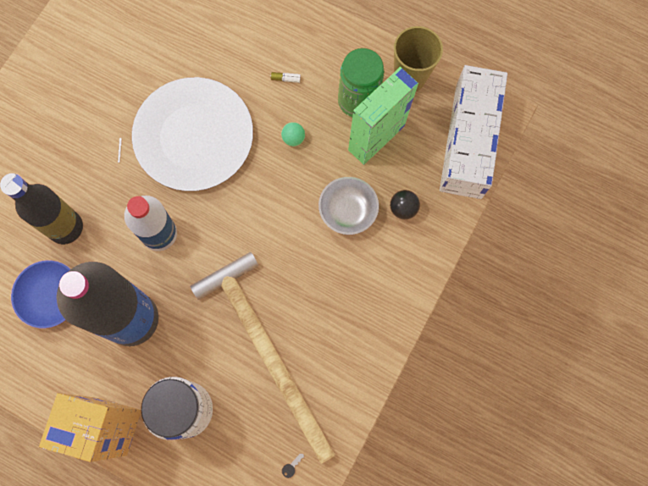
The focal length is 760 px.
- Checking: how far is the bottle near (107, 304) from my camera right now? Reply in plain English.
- Maybe 96.1 centimeters.
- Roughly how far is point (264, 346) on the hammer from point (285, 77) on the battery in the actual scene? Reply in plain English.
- Looks like 45.8 centimeters.
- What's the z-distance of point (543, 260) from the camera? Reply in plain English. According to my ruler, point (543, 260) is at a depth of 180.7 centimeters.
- You said it's 180.7 centimeters.
